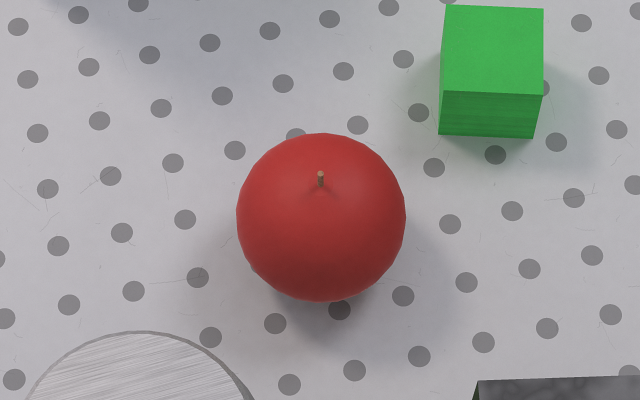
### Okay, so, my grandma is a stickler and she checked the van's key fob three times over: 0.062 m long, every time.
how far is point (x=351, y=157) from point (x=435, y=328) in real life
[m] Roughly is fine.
0.09

